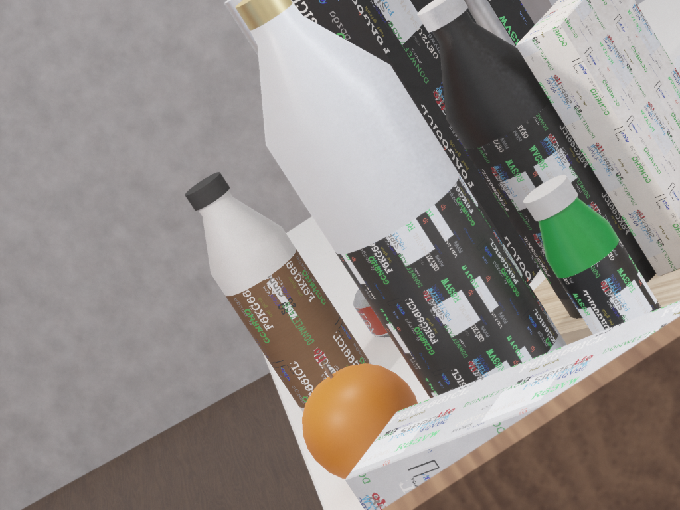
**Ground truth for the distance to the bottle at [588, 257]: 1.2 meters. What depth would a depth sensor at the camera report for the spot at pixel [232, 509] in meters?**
Around 3.79 meters.

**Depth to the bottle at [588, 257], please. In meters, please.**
1.2 meters.

